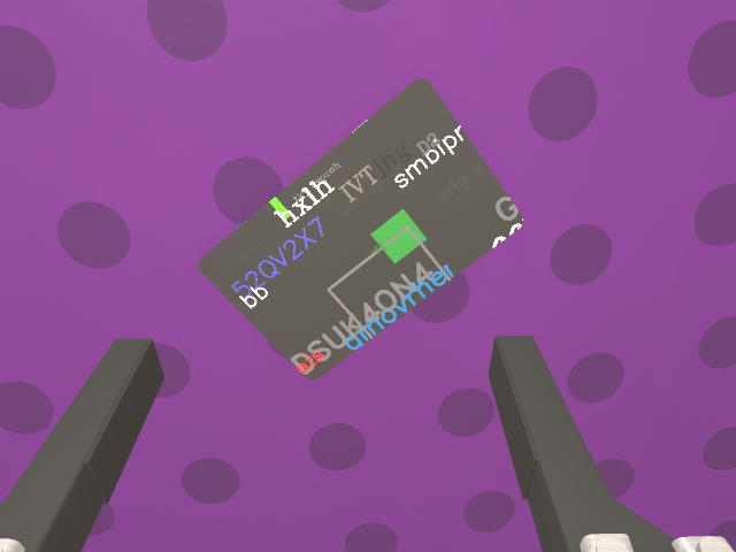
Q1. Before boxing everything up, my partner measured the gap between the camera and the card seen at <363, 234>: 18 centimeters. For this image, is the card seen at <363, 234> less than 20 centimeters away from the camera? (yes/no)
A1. Yes

